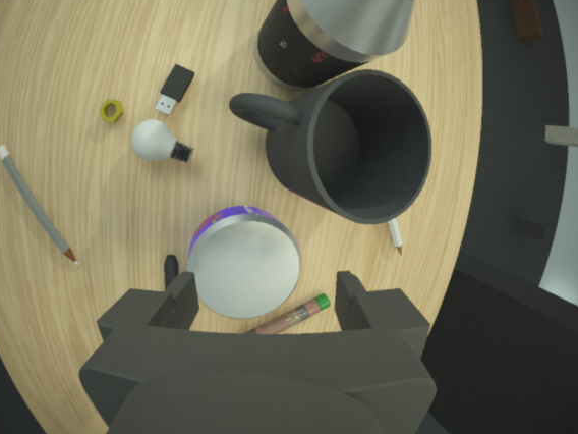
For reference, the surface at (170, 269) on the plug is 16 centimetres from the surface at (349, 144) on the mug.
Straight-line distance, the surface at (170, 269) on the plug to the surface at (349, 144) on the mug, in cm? 16 centimetres
